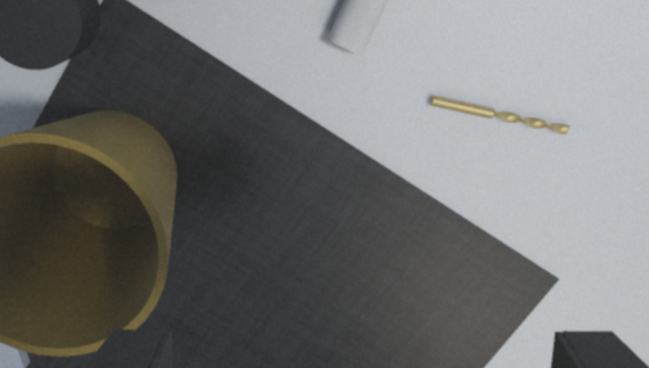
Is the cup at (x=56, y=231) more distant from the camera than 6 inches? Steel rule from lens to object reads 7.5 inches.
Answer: Yes
